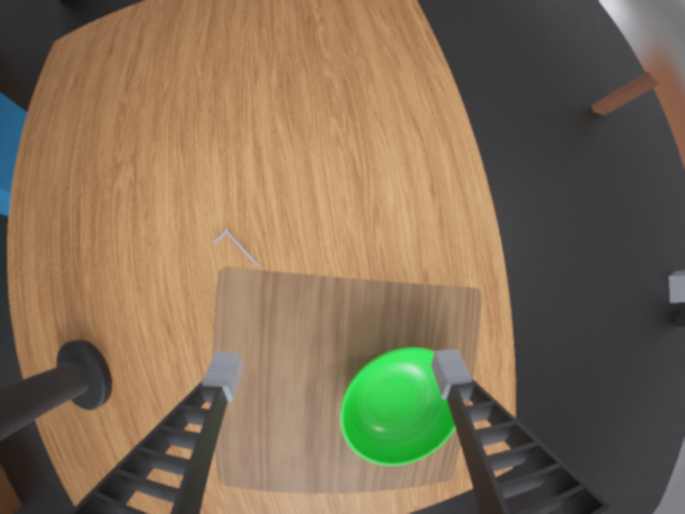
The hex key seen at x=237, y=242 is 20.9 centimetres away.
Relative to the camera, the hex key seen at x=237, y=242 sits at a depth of 20.9 centimetres.
